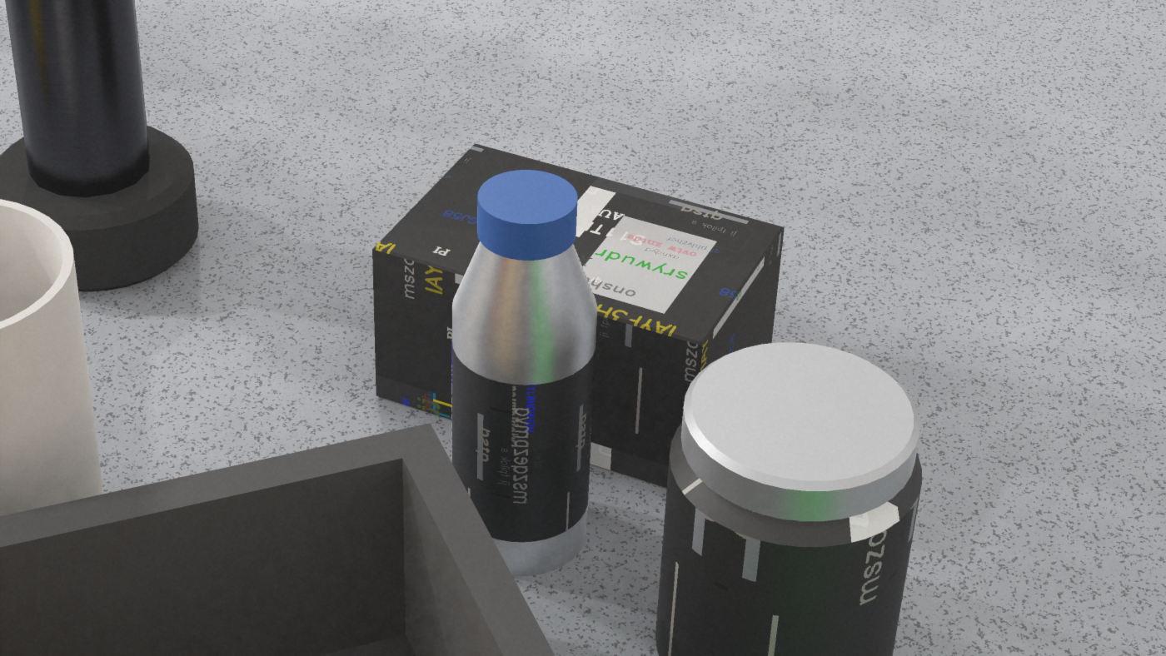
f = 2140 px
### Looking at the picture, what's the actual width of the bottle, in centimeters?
Approximately 4.4cm

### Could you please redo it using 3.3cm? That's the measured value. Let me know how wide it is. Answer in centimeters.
3.3cm

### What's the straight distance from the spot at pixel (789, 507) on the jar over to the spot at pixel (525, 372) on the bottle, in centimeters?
Approximately 7.5cm

